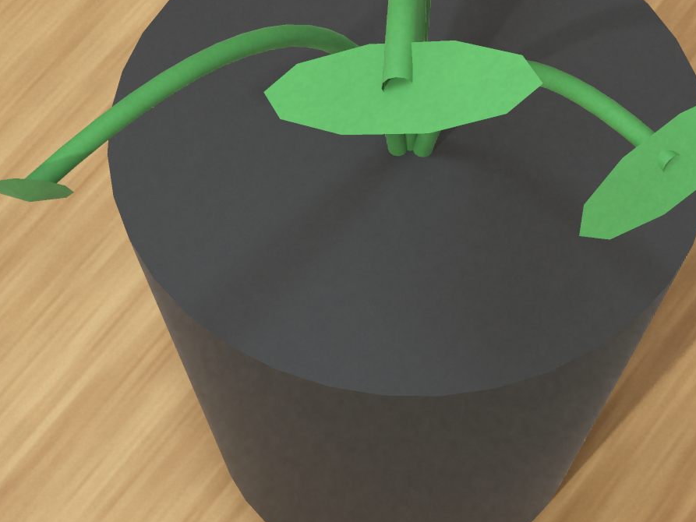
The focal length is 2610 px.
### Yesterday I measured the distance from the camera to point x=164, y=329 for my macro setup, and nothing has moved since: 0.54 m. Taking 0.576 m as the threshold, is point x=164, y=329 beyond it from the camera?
no

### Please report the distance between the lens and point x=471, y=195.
0.444 m

